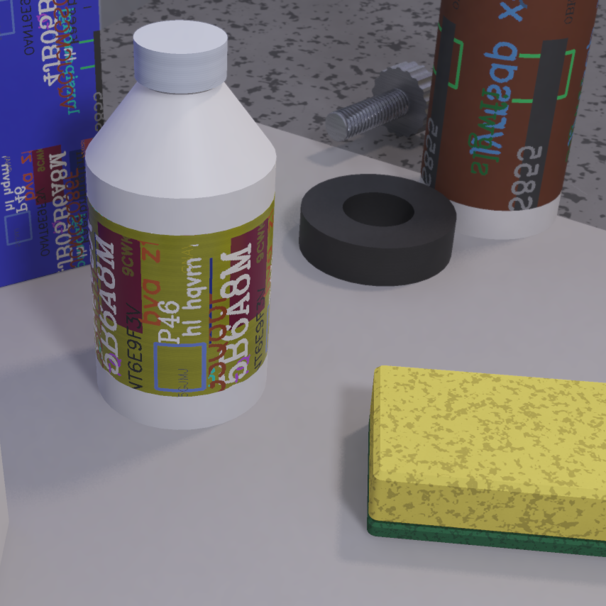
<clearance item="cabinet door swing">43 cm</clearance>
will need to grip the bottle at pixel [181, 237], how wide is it 6 cm.
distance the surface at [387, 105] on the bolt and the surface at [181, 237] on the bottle 26 cm.
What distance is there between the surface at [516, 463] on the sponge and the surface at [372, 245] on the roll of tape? 15 cm.
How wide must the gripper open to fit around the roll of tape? 7 cm.
